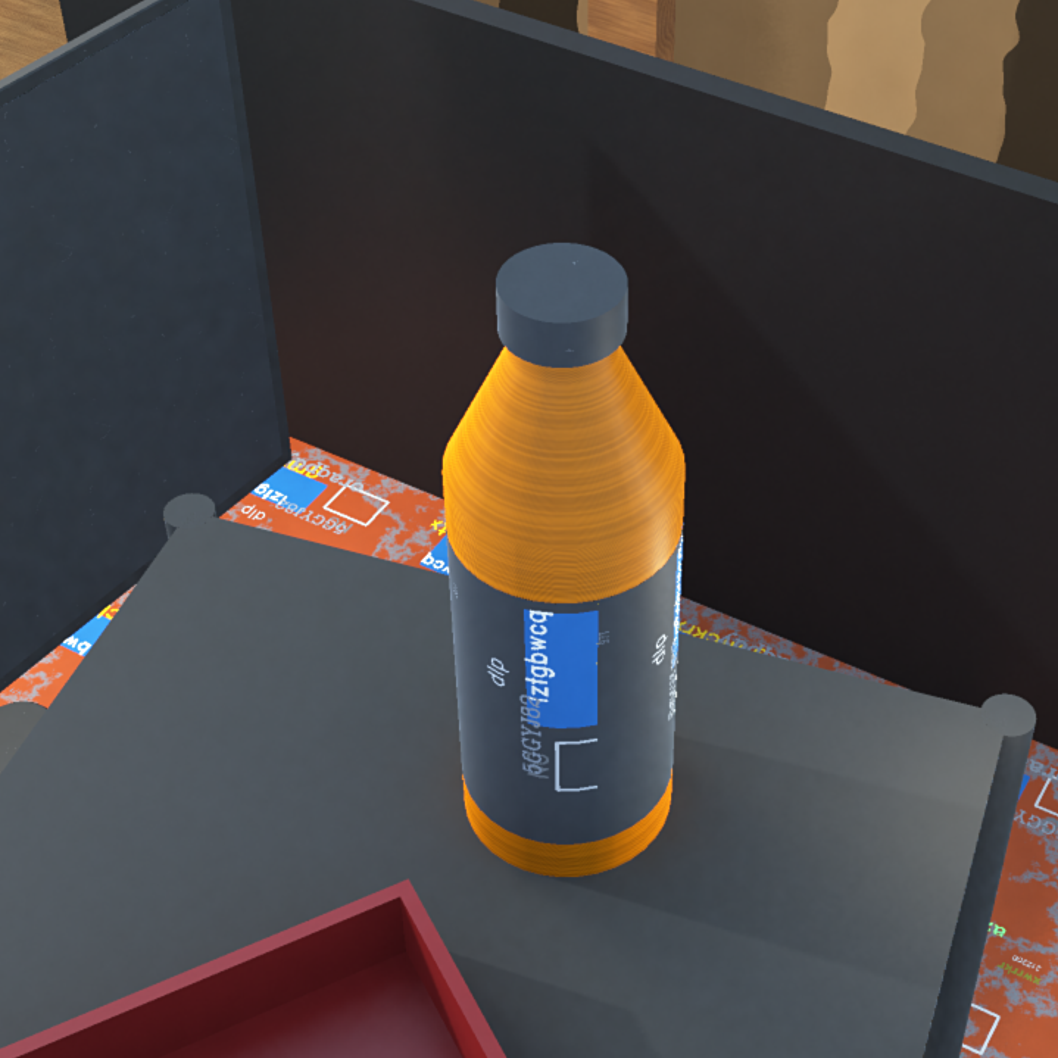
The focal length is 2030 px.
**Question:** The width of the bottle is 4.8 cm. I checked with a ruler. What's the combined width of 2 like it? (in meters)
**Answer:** 0.096 m

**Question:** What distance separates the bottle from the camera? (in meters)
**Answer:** 0.404 m

